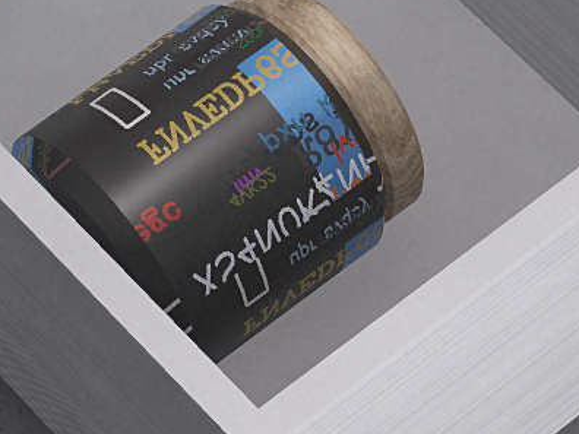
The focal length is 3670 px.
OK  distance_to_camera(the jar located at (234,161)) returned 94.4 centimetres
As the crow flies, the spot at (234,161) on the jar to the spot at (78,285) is 7.2 centimetres.
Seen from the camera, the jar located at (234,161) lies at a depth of 94.4 centimetres.
